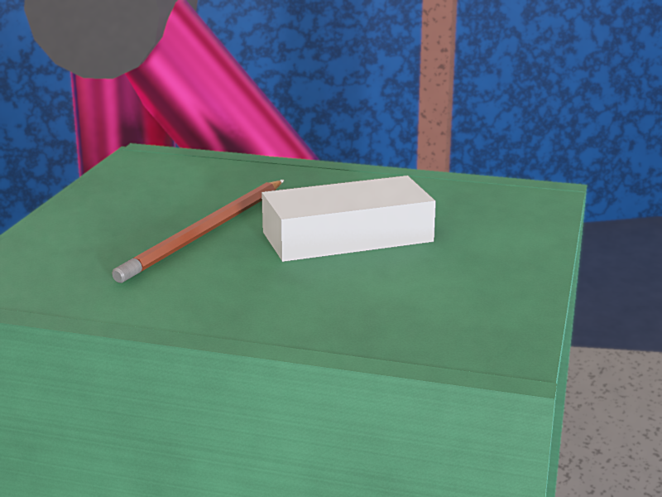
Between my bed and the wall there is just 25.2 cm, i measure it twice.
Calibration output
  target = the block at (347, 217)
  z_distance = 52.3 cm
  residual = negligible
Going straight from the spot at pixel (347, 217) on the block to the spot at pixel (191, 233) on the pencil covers 7.9 cm.
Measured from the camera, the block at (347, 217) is 52.3 cm away.
